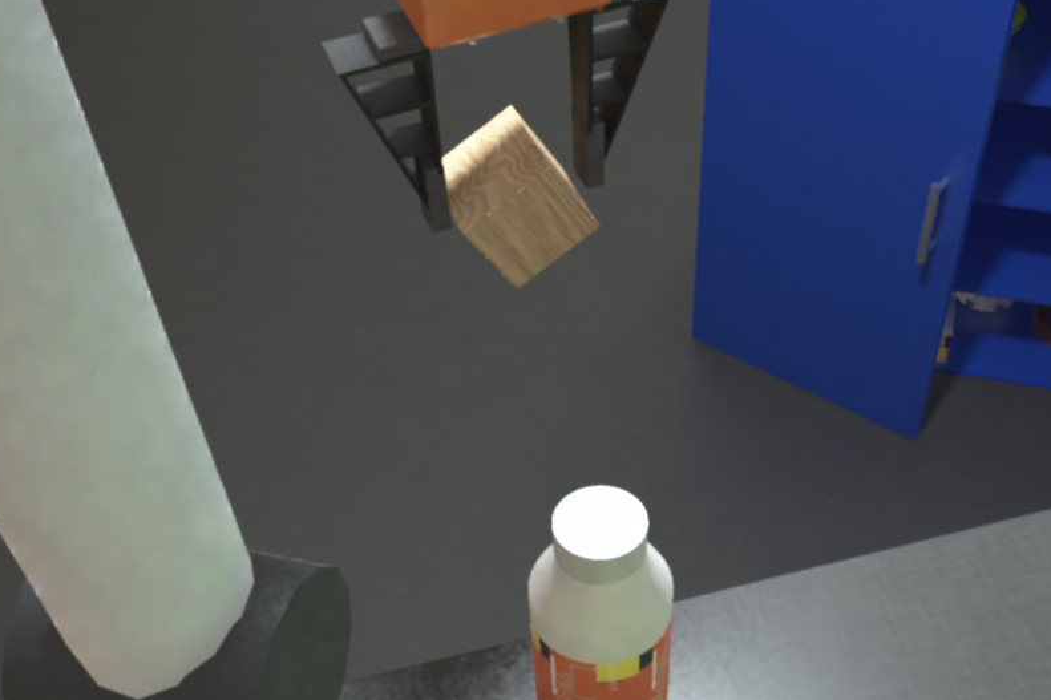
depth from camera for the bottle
430 millimeters.

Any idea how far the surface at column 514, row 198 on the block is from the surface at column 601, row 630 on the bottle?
199 millimeters.

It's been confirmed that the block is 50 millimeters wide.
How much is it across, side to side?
50 millimeters.

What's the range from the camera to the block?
570 millimeters.

